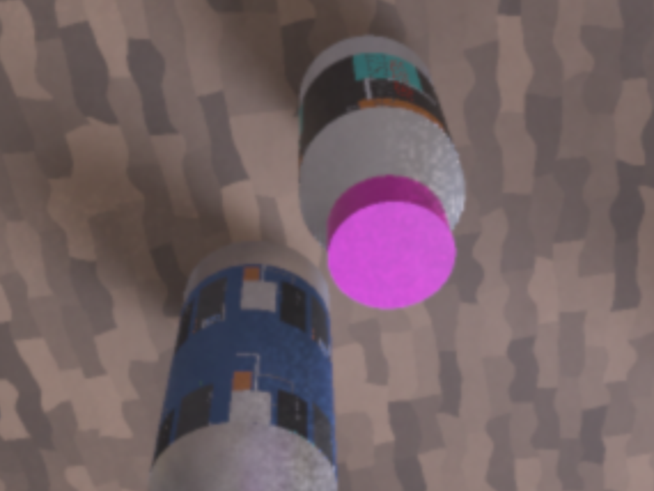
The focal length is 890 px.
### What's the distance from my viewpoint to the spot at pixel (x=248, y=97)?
Roughly 28.7 cm from the viewpoint.

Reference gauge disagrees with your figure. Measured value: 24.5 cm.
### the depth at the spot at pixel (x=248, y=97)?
The camera is 24.5 cm from the spot at pixel (x=248, y=97).

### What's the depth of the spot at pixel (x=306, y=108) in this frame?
The depth is 22.1 cm.

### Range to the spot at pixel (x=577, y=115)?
The camera is 25 cm from the spot at pixel (x=577, y=115).

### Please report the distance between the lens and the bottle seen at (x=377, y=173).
18.3 cm.

